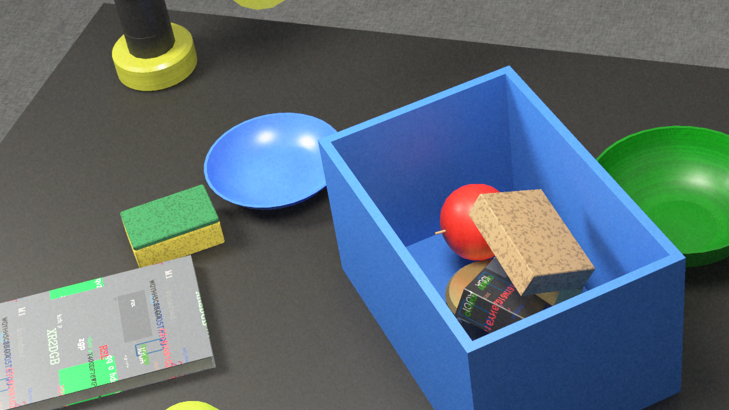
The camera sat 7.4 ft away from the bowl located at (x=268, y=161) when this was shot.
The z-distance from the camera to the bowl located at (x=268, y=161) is 7.4 ft.
